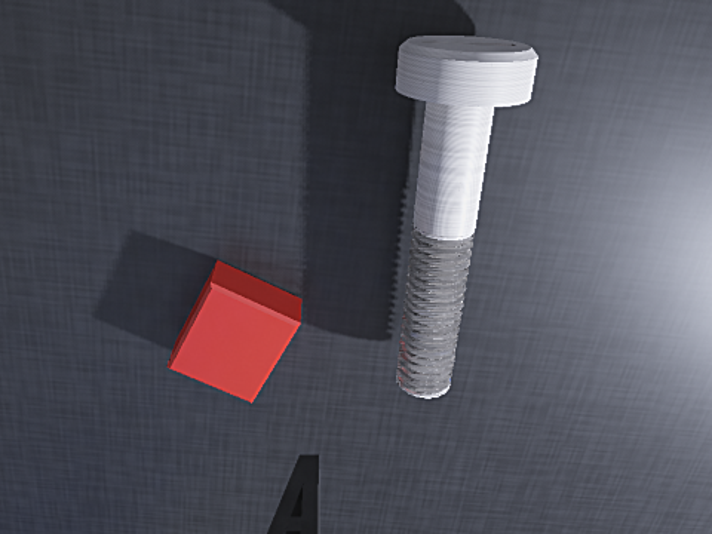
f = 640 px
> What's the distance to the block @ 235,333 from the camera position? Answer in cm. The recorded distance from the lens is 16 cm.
16 cm
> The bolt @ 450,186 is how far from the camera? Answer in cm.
14 cm
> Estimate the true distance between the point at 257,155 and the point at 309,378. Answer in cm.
7 cm
